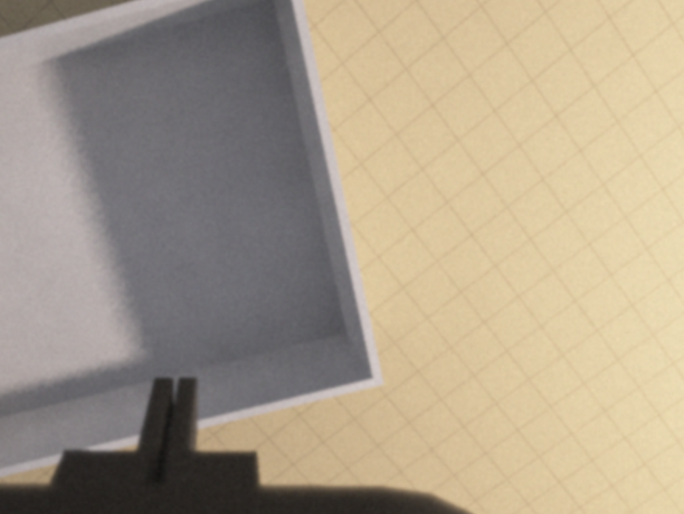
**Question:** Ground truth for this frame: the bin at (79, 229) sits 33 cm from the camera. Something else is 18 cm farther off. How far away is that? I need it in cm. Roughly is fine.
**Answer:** 51 cm

